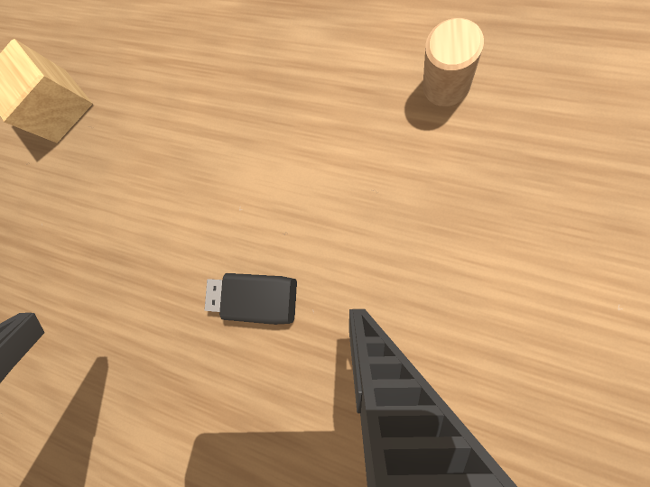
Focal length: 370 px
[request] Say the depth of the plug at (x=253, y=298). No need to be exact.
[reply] approx. 6 in
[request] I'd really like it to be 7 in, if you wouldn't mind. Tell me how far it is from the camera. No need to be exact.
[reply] approx. 6 in
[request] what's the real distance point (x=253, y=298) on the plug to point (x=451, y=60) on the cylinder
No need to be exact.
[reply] approx. 5 in
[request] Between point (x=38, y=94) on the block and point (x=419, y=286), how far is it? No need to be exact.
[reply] approx. 8 in
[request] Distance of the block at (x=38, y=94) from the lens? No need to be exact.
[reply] approx. 7 in
